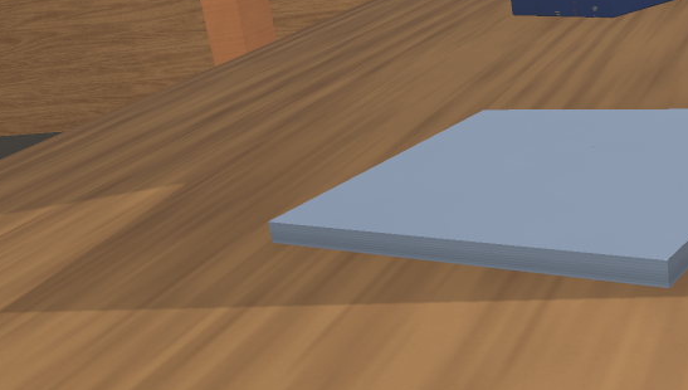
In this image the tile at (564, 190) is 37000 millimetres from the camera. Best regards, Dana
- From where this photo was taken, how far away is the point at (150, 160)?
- 359 millimetres
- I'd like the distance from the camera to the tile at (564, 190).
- I think there's been a mix-up: it looks like 227 millimetres, not 37000 millimetres.
